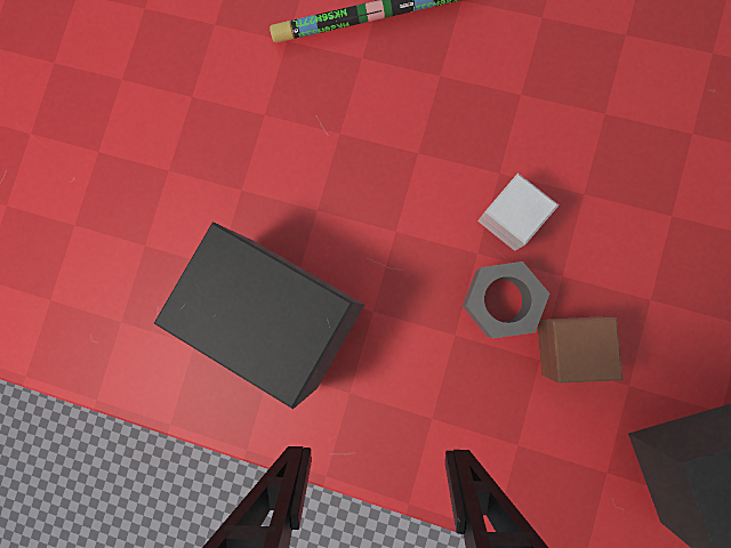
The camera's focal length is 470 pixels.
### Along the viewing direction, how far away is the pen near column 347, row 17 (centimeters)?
28.2 centimetres

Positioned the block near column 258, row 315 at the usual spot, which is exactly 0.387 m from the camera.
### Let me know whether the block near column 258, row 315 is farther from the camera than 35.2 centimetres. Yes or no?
Yes

